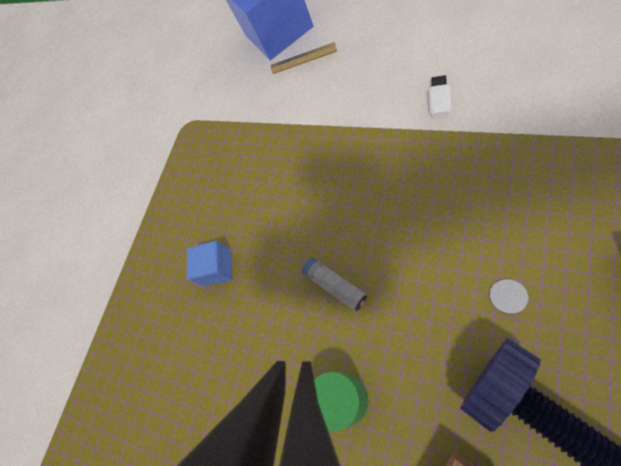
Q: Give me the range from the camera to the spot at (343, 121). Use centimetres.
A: 34 centimetres.
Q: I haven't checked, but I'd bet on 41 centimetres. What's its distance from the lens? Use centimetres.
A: 34 centimetres.
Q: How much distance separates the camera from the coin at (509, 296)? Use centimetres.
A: 25 centimetres.
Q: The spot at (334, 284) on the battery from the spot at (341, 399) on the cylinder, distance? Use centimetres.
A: 8 centimetres.
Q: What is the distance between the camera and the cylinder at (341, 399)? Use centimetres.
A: 23 centimetres.
